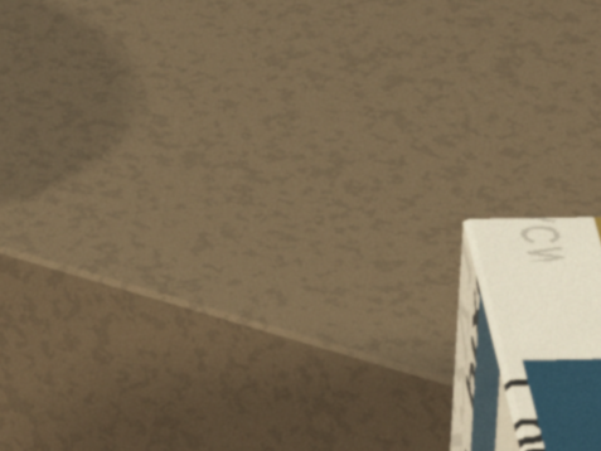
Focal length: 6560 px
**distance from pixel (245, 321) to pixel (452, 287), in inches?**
1.4 inches

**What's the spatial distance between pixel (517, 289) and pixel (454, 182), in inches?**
8 inches

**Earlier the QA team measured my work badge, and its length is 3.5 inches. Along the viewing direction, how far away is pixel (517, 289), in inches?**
33.3 inches

